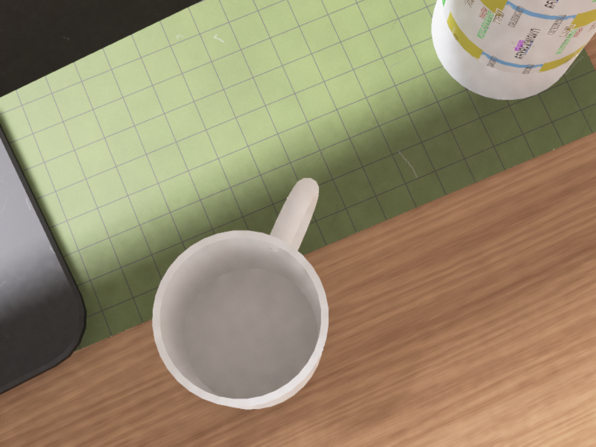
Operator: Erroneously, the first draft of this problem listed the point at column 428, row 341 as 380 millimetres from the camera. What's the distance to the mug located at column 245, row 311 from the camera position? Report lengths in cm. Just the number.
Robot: 49.9
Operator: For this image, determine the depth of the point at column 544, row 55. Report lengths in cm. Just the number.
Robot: 46
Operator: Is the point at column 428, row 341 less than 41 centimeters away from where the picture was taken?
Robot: nope
